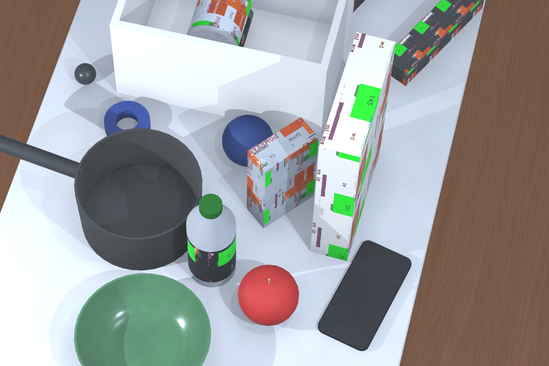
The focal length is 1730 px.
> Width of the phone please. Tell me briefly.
The true width of the phone is 0.07 m.
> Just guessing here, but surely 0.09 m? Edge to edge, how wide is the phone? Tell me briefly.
The width of the phone is 0.07 m.
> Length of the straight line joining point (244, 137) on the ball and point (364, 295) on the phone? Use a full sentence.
A string stretched from point (244, 137) on the ball to point (364, 295) on the phone would measure 0.27 m.
